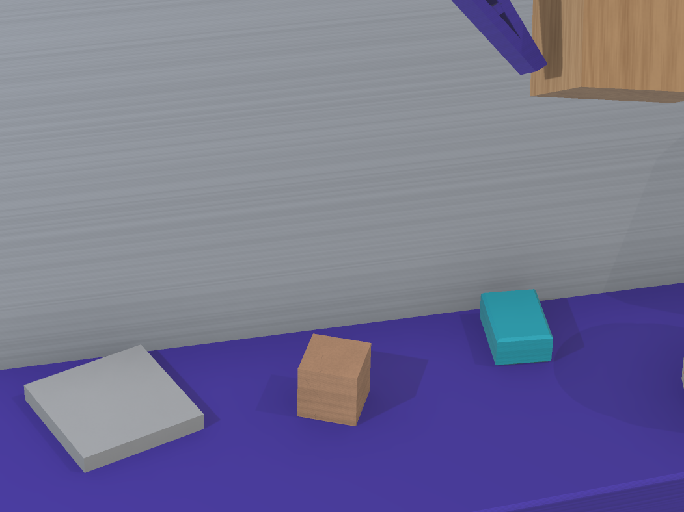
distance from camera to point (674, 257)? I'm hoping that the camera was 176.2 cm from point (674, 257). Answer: 121.3 cm
